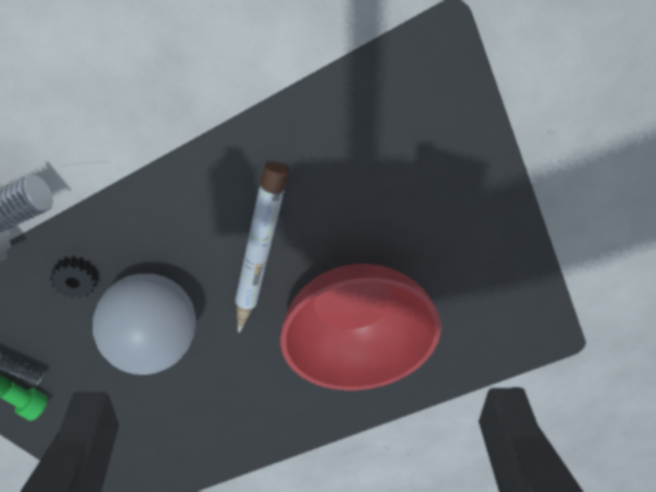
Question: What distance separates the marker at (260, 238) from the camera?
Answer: around 316 millimeters

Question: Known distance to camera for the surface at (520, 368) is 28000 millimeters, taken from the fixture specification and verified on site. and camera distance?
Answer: About 426 millimeters, going by the photo. Is 28000 millimeters a typo?

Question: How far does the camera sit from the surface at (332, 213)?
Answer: around 327 millimeters

